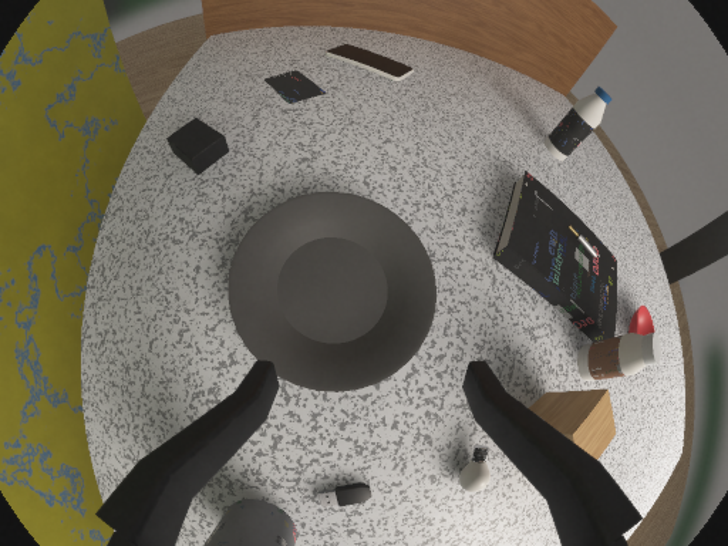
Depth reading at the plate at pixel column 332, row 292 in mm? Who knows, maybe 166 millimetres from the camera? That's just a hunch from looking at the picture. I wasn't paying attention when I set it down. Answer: Looks like 190 millimetres.
